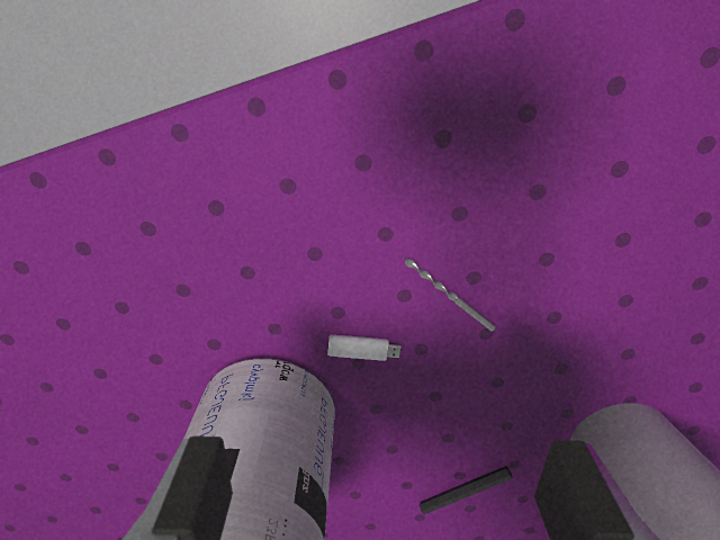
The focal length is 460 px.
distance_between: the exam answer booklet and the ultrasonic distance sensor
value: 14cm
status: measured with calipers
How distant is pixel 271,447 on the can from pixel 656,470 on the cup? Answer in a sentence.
It comes to 18cm.

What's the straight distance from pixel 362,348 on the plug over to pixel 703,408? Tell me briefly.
About 20cm, straight-line.

